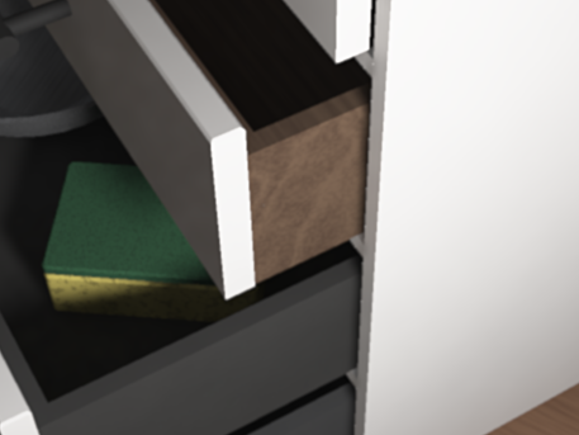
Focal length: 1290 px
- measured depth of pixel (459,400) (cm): 62
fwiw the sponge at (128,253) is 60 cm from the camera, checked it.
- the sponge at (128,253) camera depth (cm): 60
